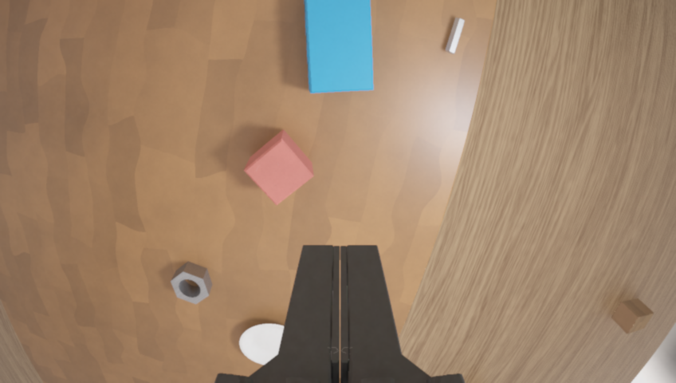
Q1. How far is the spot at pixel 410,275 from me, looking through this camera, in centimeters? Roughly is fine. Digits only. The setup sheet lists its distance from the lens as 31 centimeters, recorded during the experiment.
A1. 31

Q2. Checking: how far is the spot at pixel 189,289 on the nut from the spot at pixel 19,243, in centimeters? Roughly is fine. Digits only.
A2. 22

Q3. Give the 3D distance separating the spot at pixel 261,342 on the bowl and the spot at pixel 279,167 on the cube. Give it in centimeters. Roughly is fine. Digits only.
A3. 21

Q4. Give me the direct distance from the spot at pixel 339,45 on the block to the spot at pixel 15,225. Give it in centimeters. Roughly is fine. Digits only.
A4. 38

